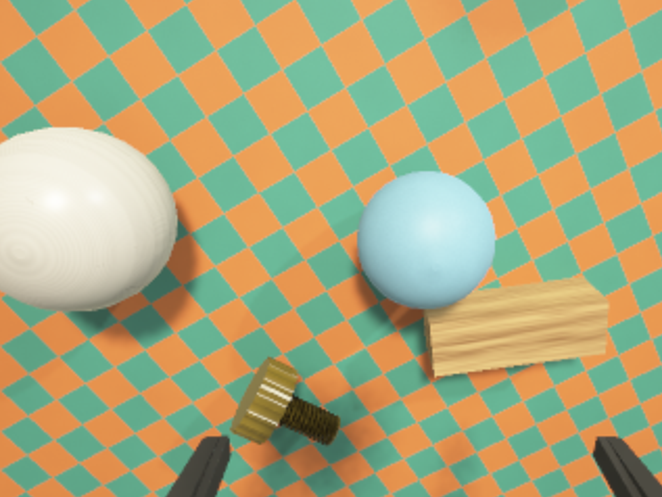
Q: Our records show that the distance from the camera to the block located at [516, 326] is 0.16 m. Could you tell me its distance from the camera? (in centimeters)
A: 16cm
